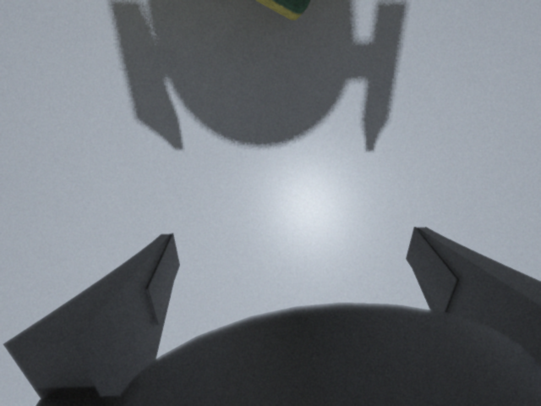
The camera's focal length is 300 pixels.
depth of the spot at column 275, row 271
18.4cm.
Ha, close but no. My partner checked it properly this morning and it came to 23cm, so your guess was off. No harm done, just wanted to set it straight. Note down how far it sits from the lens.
23cm.
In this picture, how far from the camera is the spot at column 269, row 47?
15.9cm.
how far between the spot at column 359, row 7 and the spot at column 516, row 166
13.9cm.
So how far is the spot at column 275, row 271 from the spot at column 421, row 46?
17.1cm.
